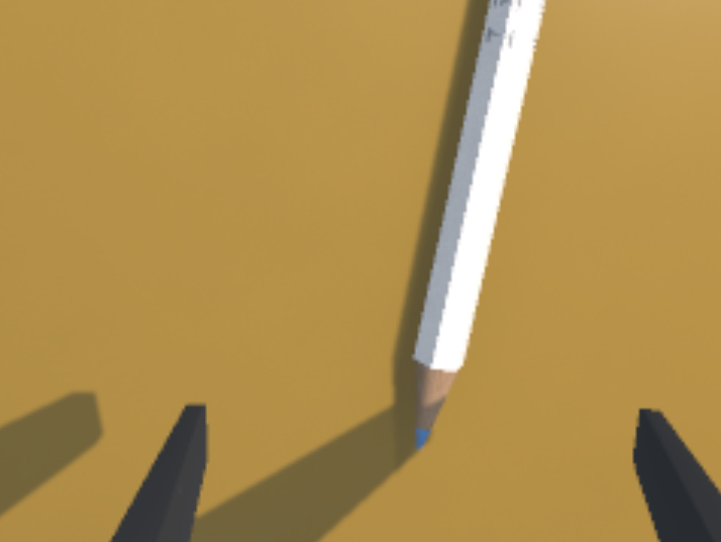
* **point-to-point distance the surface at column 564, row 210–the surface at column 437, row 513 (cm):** 7
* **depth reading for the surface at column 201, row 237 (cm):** 19
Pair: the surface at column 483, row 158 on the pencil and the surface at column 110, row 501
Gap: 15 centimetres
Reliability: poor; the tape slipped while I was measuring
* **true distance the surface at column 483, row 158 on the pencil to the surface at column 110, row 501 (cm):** 10
